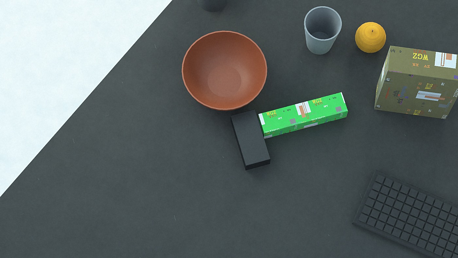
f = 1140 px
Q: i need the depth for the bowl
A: 2.53 meters
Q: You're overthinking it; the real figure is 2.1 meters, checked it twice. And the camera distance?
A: 2.1 meters
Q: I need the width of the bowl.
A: 0.15 meters
